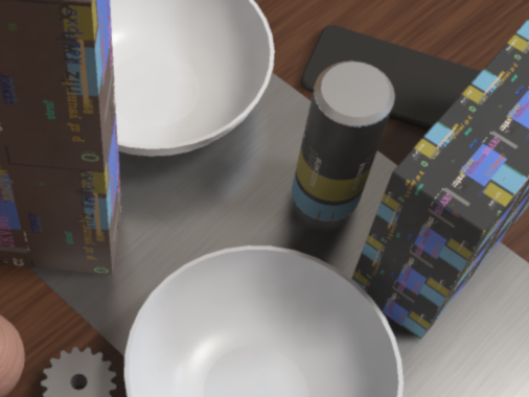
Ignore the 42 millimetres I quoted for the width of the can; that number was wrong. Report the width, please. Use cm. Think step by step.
Depth ≈ 70.8 cm
Endpoints: (304, 129), (375, 153)
Span in the image = sqrt((375 - 304)^2 + (153 - 129)^2) = 75 px
Focal length ≈ 1030 px
Actual span = depth * span in the image / focal length = 70.8 * 75 / 1030 = 5.2 cm
